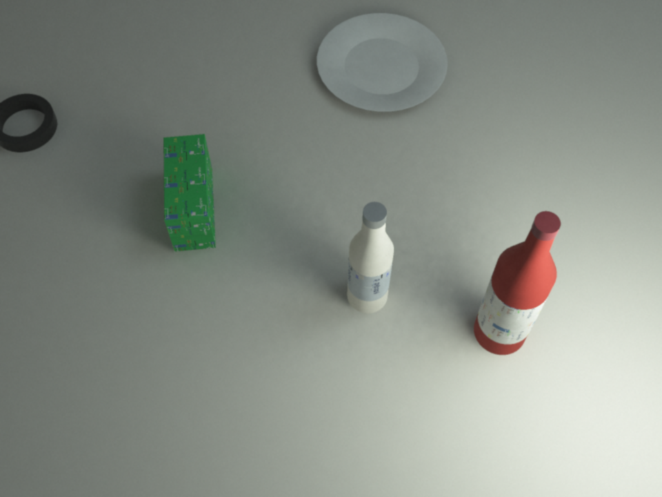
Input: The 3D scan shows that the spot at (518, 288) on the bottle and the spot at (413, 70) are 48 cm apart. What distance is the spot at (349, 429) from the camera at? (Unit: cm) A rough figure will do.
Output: Roughly 95 cm
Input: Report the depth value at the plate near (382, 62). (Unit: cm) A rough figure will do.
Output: Roughly 123 cm
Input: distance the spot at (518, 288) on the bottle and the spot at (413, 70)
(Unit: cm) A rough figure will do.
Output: 48 cm
